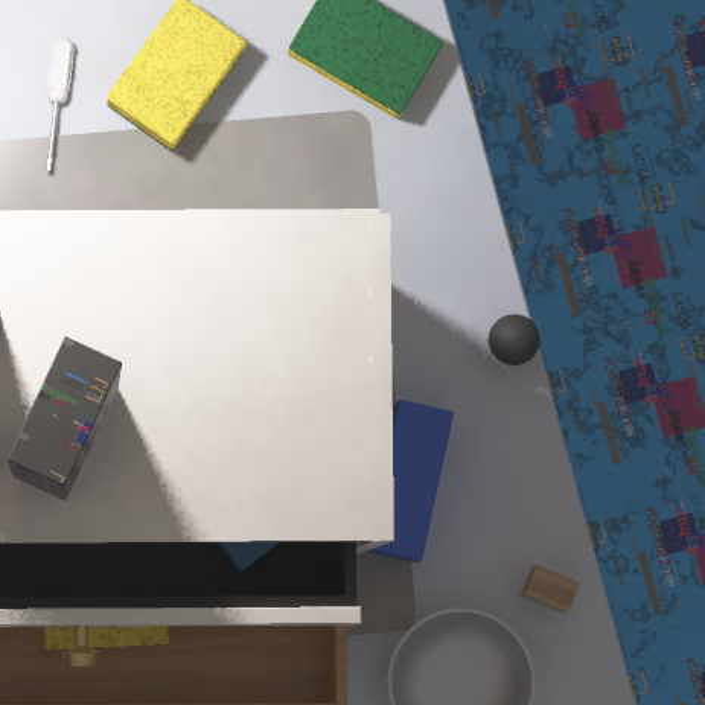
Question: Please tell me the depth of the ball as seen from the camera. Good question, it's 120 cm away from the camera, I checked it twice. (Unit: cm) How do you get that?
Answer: Distance from the camera = 120.0 cm, as given
There's nothing to calculate: the depth is 120.0 cm.
